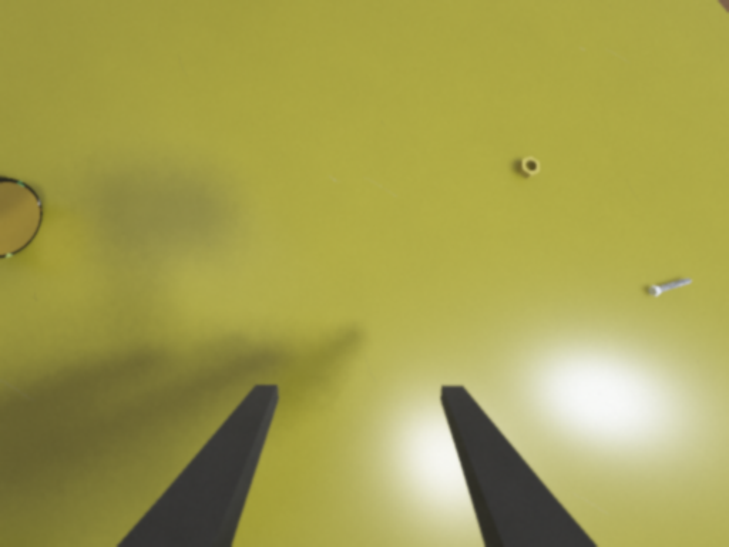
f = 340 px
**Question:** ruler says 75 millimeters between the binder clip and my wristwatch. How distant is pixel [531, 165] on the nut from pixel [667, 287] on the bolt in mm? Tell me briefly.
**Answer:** Roughly 96 millimeters in a straight line.

